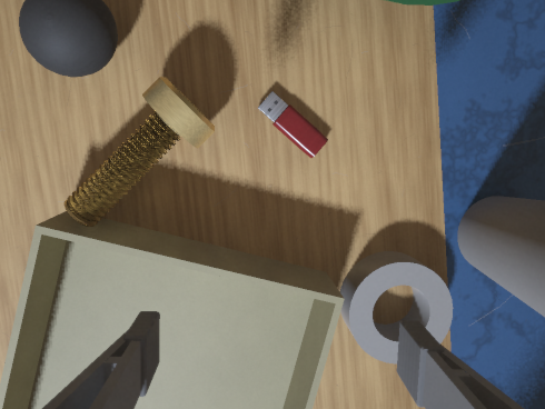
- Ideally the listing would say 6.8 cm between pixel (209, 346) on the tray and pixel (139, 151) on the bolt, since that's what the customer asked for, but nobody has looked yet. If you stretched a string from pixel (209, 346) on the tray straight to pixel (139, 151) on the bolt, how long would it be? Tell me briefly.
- The distance from pixel (209, 346) on the tray to pixel (139, 151) on the bolt is 12 cm.
